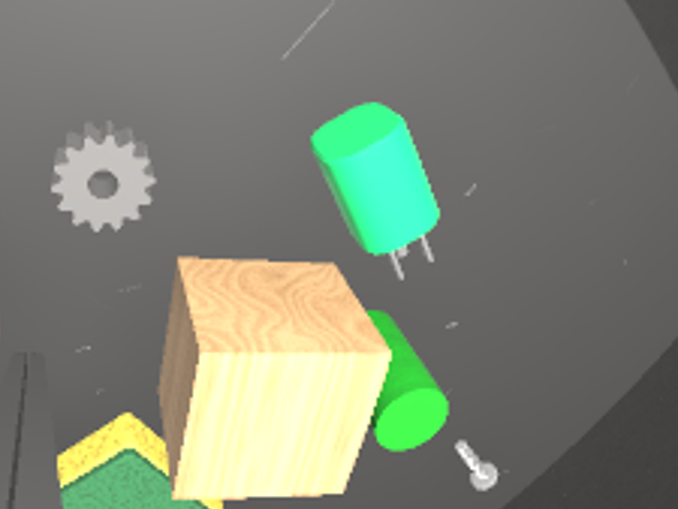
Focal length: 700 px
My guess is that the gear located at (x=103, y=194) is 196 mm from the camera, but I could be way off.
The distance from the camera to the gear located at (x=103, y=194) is 219 mm.
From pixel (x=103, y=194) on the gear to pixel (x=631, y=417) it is 1963 mm.
